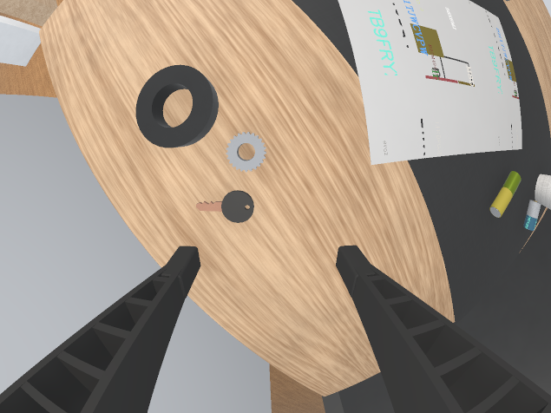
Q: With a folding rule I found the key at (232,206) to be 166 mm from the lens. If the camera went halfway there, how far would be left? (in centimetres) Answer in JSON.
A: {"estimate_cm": 8.3}
